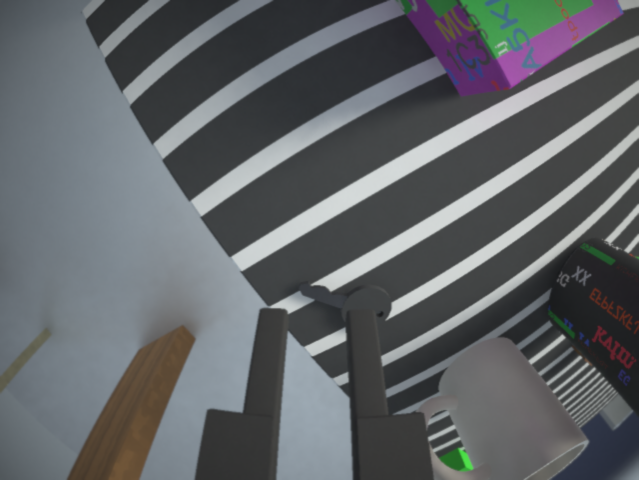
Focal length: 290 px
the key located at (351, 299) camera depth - 13.7 cm
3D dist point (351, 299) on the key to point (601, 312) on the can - 14.6 cm
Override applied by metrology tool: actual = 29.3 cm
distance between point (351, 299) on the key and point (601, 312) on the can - 29.3 cm
